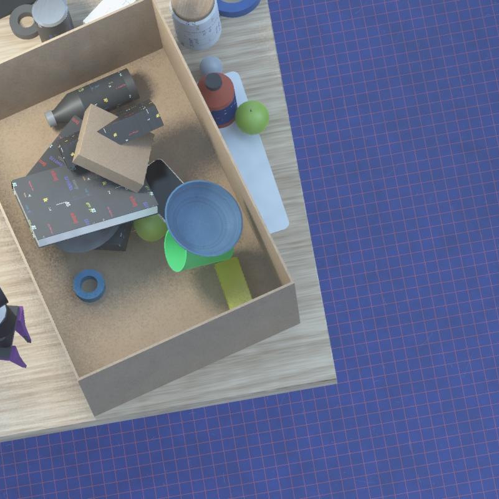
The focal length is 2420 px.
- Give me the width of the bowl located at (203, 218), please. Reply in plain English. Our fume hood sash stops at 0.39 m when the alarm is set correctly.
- Close to 0.14 m.
